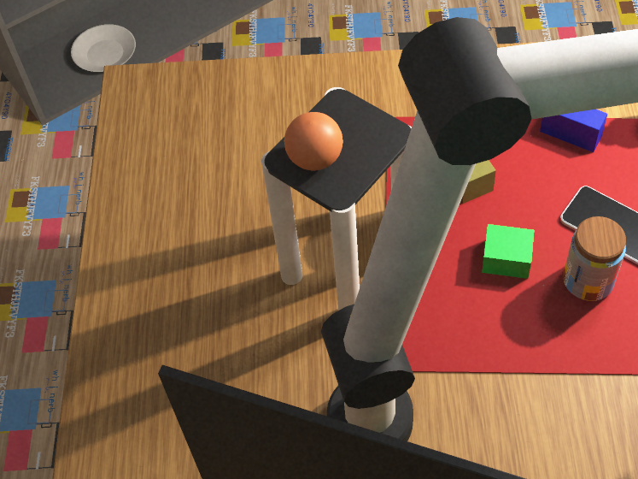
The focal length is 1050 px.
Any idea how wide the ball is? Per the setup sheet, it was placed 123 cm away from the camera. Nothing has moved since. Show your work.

Depth ~ 123.0 cm (given)
Opposite edges: (284, 141), (342, 141)
Size in pixels = 342 - 284 = 58 px
True size = depth * size in pixels / focal length = 123.0 * 58 / 1050 = 6.8 cm
